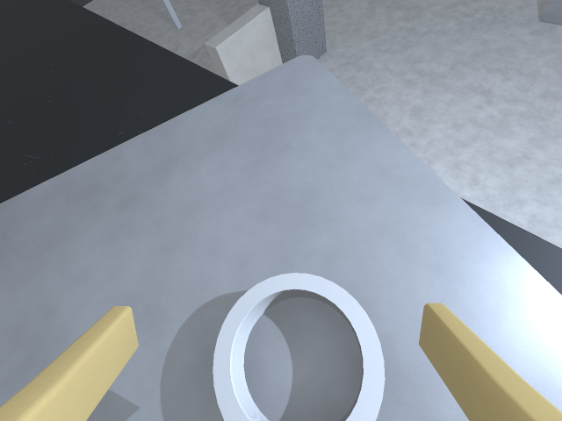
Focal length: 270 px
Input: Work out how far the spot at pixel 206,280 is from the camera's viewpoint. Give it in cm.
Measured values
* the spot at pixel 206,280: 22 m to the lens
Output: Roughly 21.5 centimetres. The 22 m figure must have the wrong number or unit.
